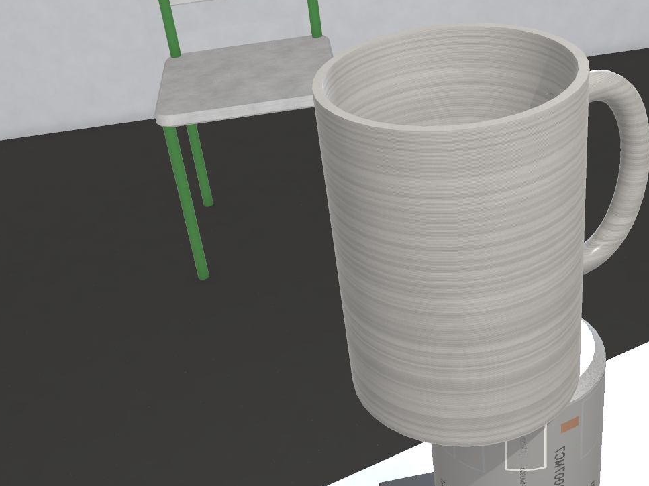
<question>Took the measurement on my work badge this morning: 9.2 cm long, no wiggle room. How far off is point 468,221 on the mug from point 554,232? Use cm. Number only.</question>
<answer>2.9</answer>
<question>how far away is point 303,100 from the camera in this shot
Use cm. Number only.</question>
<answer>210.1</answer>
